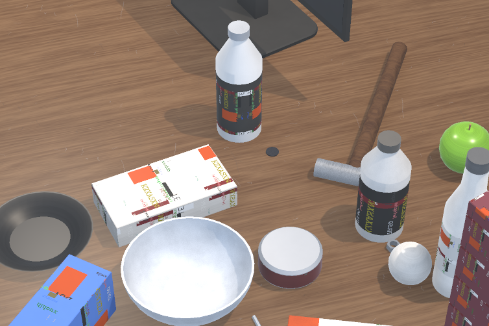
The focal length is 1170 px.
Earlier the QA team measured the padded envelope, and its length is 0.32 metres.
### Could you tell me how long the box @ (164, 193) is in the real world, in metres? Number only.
0.18

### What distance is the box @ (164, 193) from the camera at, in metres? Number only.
1.6

